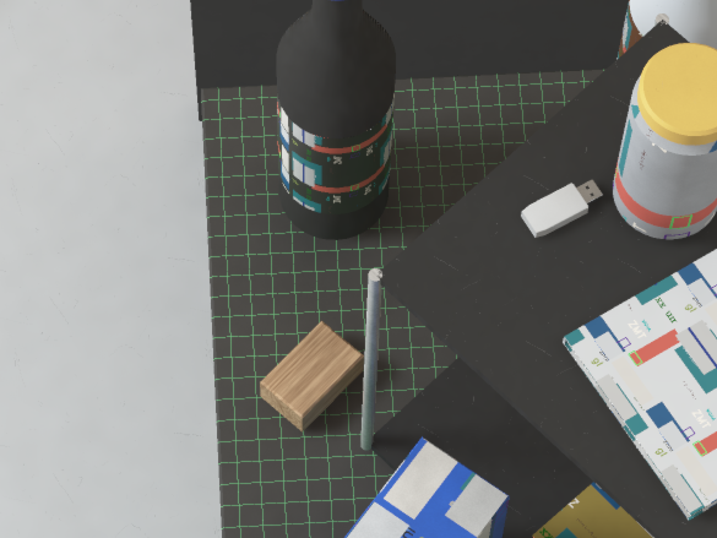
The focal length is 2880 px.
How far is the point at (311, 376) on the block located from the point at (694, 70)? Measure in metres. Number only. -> 0.43
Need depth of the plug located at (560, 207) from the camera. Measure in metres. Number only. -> 1.68
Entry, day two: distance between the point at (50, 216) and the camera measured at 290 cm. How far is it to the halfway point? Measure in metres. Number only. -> 1.45
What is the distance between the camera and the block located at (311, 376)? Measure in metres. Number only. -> 2.06
